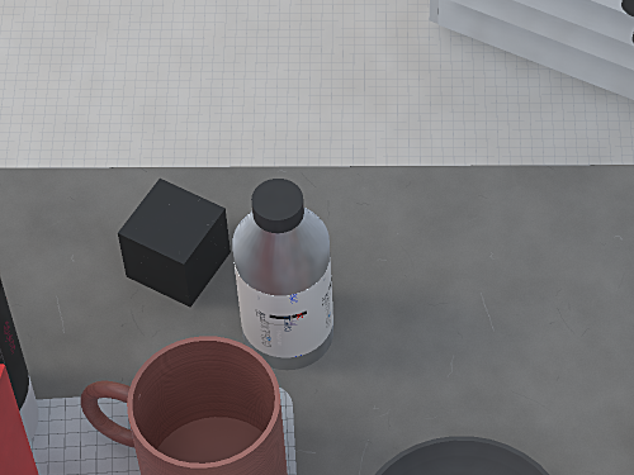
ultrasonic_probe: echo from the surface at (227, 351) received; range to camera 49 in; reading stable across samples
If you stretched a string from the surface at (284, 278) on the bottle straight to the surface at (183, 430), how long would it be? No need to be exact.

The 3D distance between the surface at (284, 278) on the bottle and the surface at (183, 430) comes to 5 in.

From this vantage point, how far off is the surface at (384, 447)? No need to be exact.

The surface at (384, 447) is at a depth of 51 in.

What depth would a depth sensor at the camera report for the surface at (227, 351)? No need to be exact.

The range from the camera to the surface at (227, 351) is 49 in.

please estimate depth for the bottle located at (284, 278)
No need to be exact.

The bottle located at (284, 278) is at a depth of 49 in.

